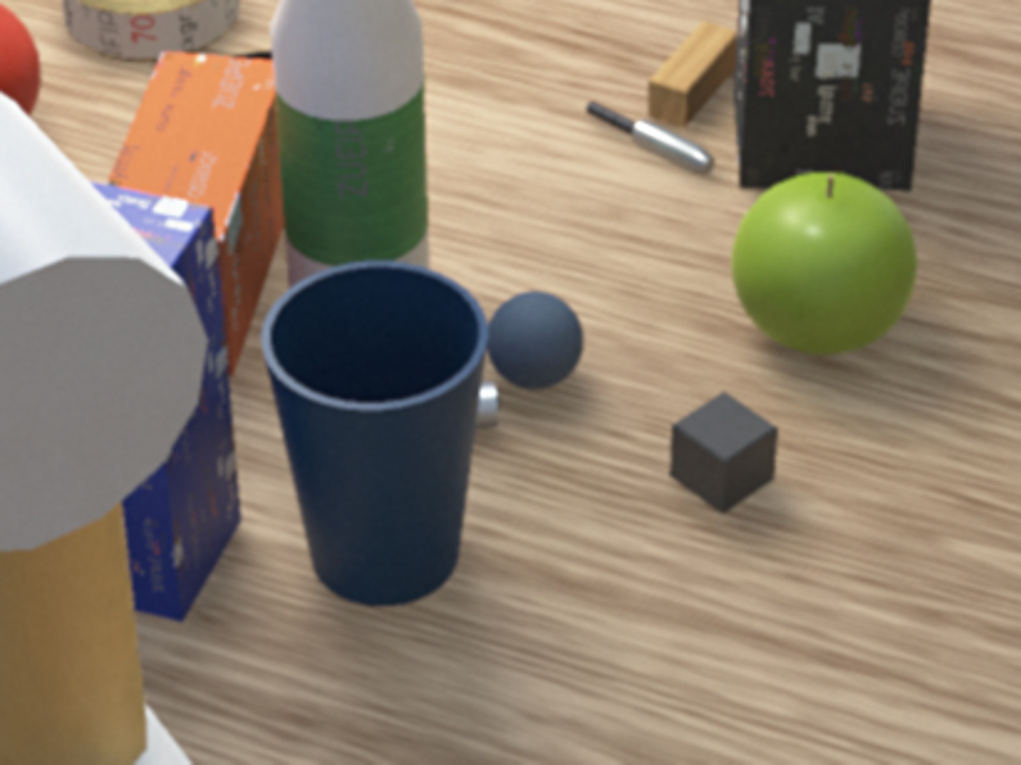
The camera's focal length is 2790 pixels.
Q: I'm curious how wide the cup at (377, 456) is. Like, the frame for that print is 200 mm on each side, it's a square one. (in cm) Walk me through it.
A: Distance from the camera ≈ 99.4 cm
Edges: (289, 454), (477, 411)
Apparent size = sqrt((477 - 289)^2 + (454 - 411)^2) = 193 px
Physical size = distance from the camera * apparent size / focal length = 99.4 * 193 / 2790 = 6.9 cm
